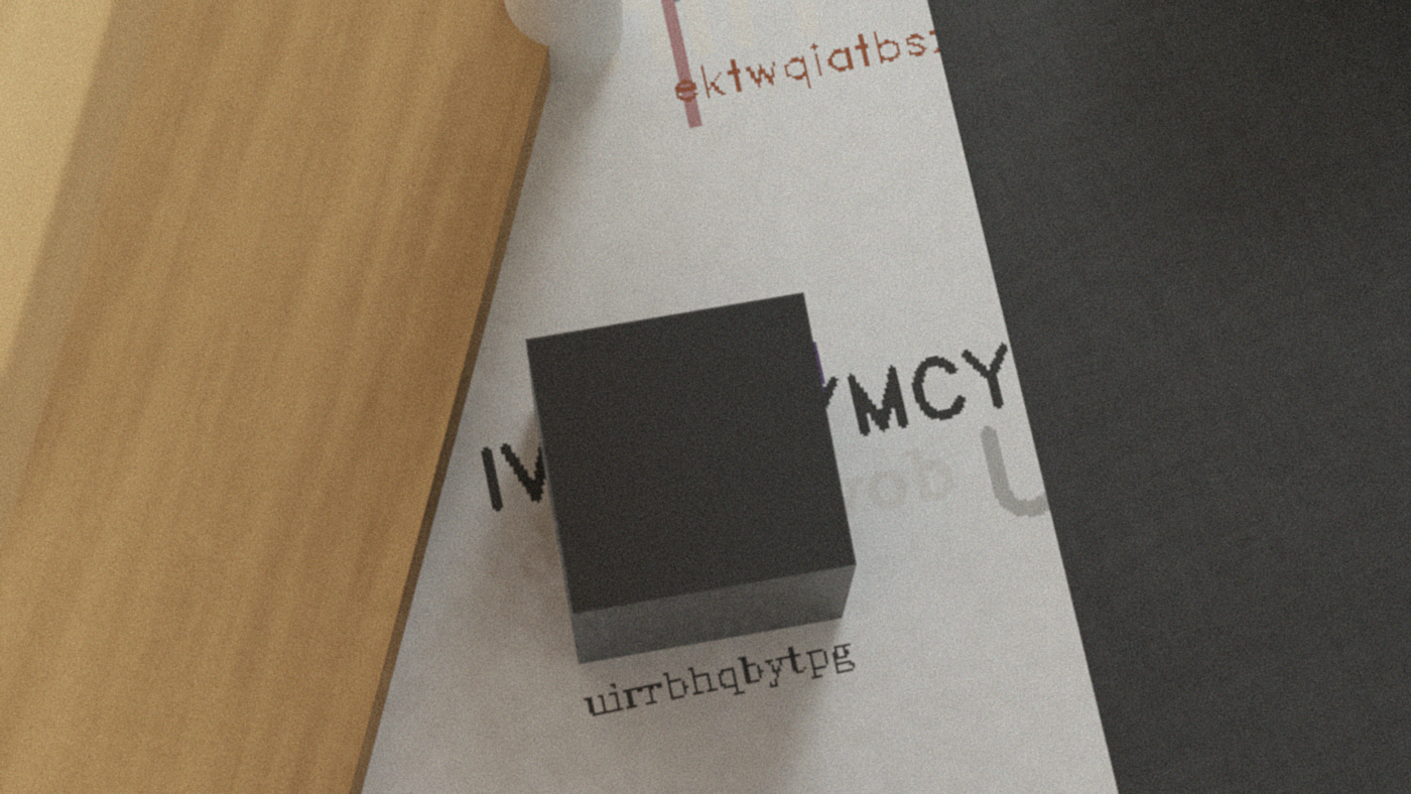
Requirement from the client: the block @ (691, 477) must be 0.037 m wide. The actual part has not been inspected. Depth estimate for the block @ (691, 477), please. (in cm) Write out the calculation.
Physical span: about 3.7 cm
Edges: (551, 501), (835, 452)
Apparent span = sqrt((835 - 551)^2 + (501 - 452)^2) = 288 px
Focal length: about 3730 px
Distance = focal length * physical span / apparent span = 3730 * 3.7 / 288 = 47.9 cm
